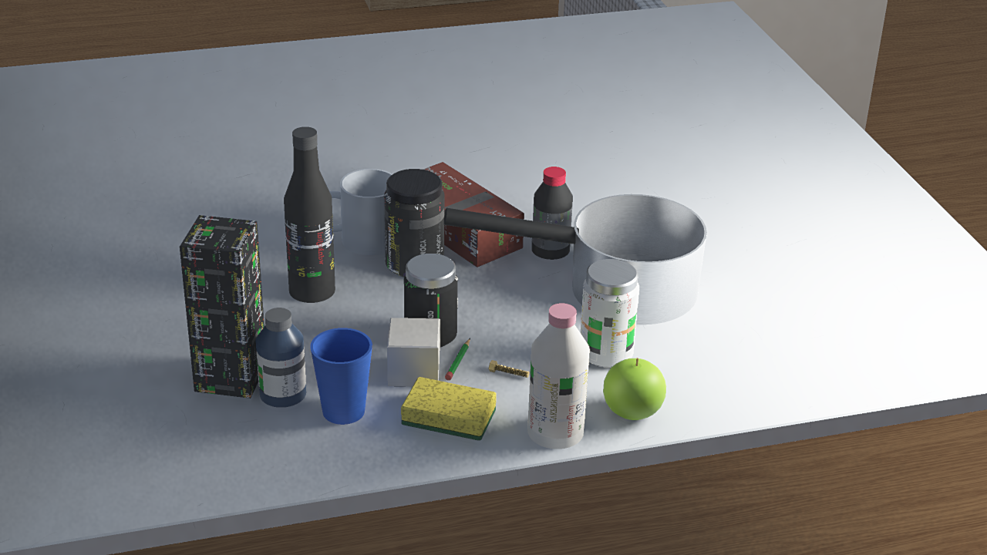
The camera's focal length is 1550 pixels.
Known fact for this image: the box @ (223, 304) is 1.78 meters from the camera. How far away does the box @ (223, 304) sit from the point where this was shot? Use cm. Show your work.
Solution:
Depth = 178.0 cm, as given
So the depth is 178.0 cm.
